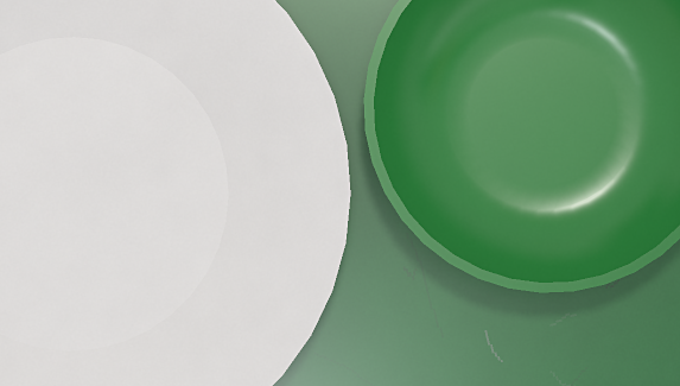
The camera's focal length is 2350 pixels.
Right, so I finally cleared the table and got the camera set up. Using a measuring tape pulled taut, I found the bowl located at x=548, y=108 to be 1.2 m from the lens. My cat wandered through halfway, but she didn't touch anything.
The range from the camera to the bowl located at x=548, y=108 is 1.2 m.
